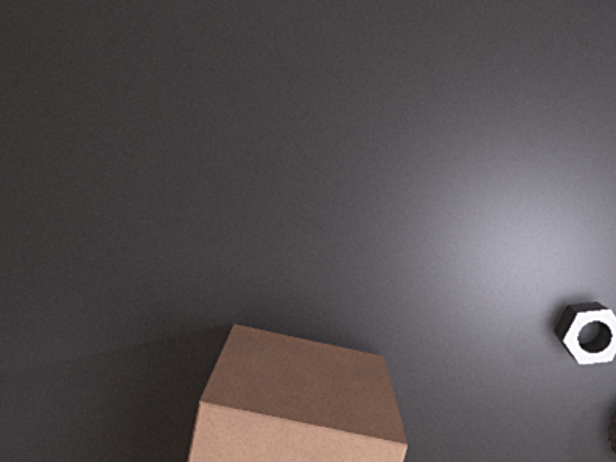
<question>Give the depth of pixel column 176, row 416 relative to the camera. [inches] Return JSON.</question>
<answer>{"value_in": 12}</answer>
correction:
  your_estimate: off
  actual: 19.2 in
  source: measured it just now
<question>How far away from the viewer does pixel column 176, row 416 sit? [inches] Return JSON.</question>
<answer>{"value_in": 19.2}</answer>
